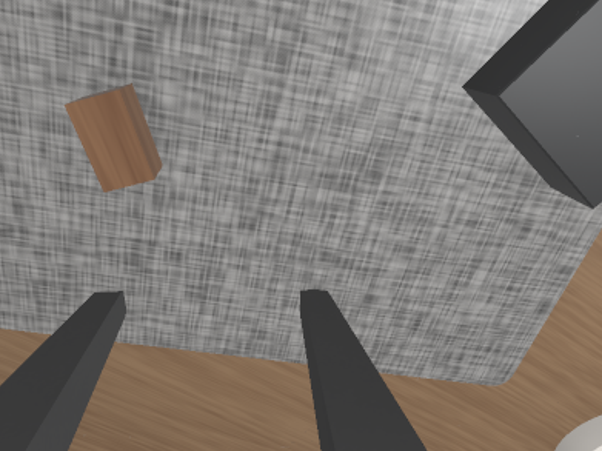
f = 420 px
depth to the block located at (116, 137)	0.18 metres
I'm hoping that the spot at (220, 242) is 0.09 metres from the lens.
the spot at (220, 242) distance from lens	0.23 metres
